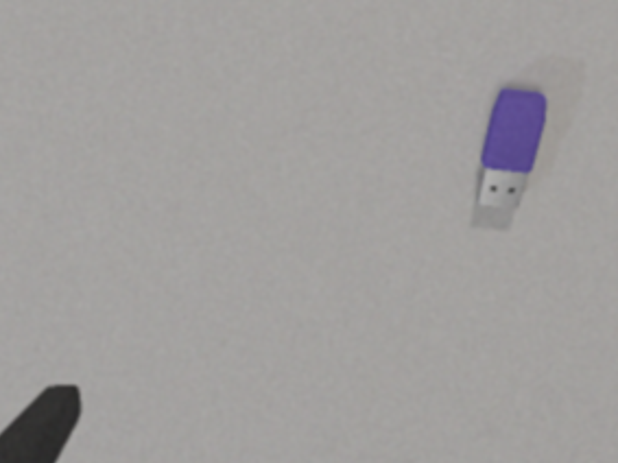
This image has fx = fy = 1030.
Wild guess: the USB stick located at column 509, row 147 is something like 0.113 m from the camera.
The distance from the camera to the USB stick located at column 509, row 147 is 0.276 m.
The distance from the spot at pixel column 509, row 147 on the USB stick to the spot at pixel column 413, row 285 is 0.055 m.
